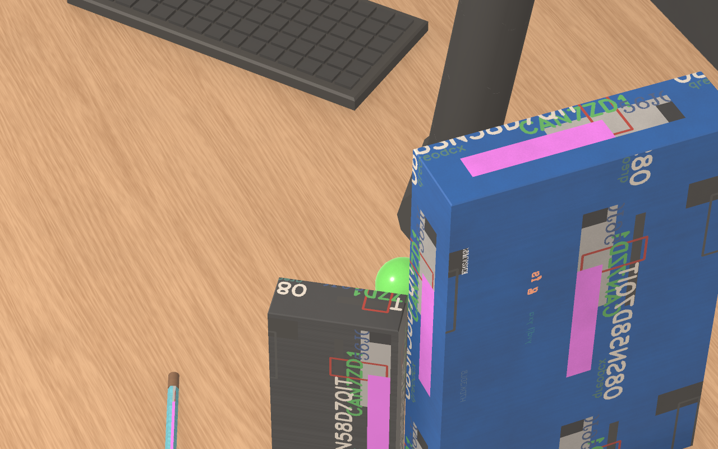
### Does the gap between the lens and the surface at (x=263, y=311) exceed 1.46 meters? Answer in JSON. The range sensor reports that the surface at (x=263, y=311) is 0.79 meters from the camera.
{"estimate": false}

